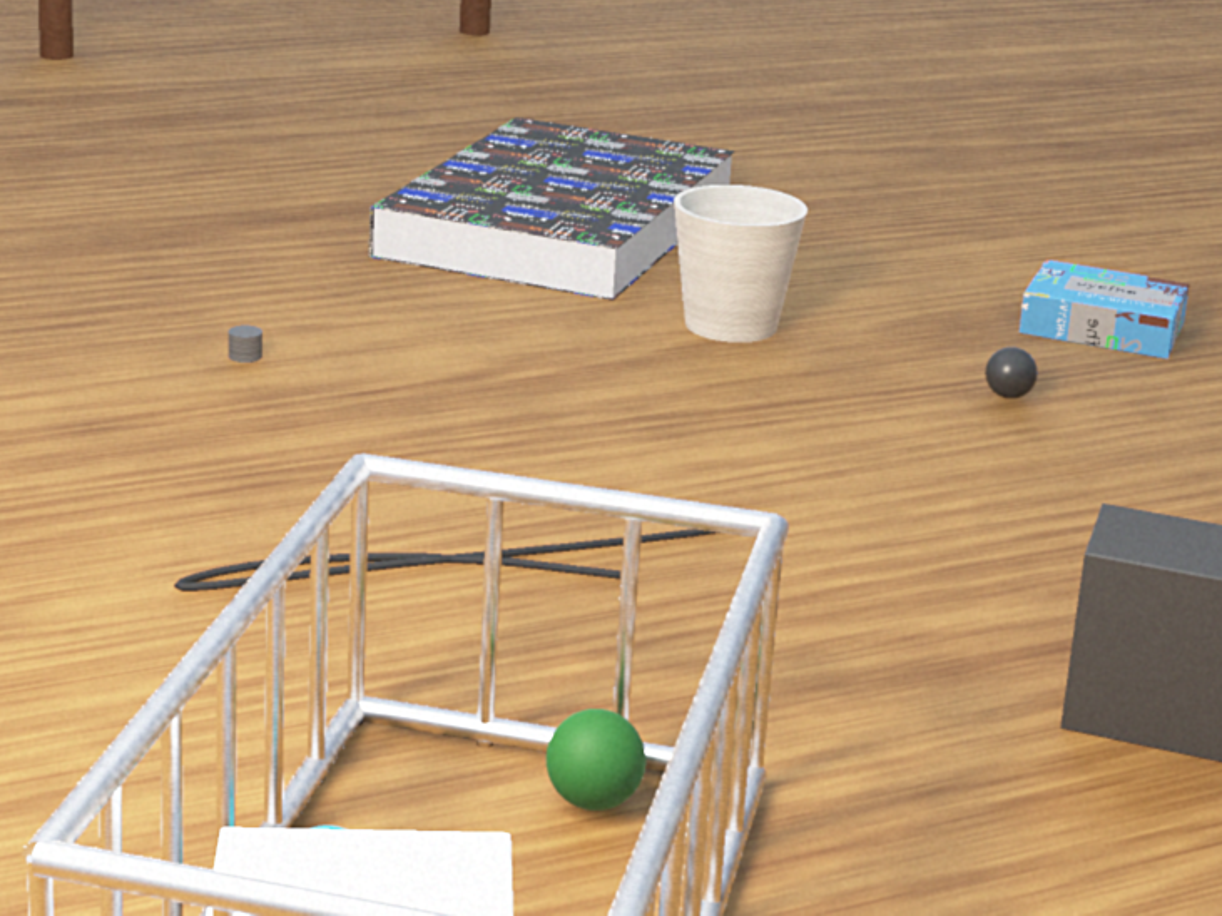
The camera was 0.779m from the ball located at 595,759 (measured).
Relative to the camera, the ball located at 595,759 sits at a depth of 0.779m.
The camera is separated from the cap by 1.152m.
